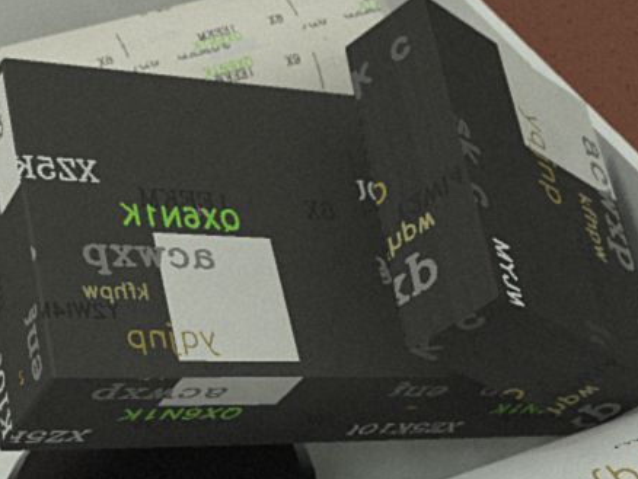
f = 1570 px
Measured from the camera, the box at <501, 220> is 14.6 in away.
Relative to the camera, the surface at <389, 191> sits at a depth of 15.2 in.
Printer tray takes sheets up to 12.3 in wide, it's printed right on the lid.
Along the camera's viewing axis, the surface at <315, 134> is 16.9 in out.
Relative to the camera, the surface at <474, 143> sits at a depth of 15 in.
